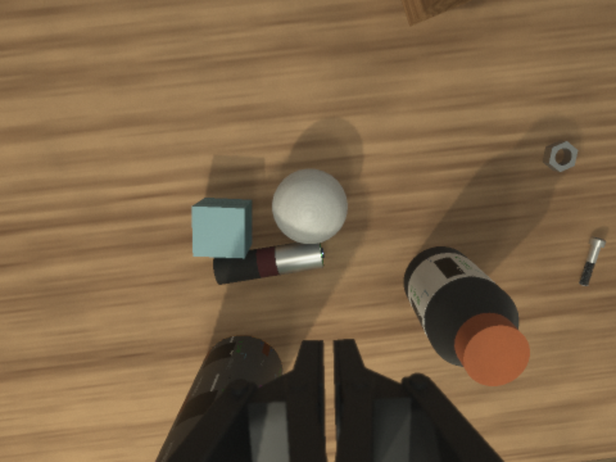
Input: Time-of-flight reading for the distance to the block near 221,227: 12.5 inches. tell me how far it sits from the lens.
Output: It's 12.5 inches away.
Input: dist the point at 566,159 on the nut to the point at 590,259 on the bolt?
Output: I get 3.4 inches.
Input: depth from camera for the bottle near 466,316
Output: Depth: 10.1 inches.
